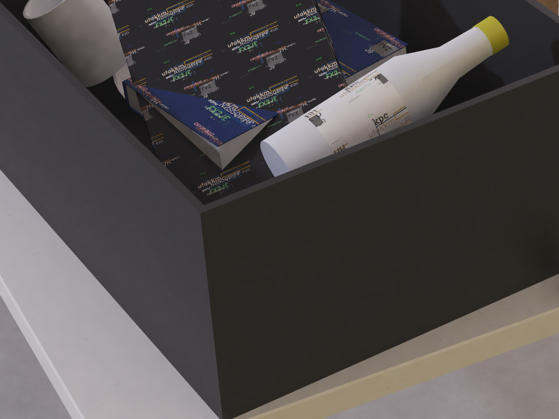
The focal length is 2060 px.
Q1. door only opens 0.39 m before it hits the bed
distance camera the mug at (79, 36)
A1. About 2.03 m from the camera.

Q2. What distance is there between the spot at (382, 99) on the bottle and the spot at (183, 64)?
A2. Somewhere around 0.23 m.

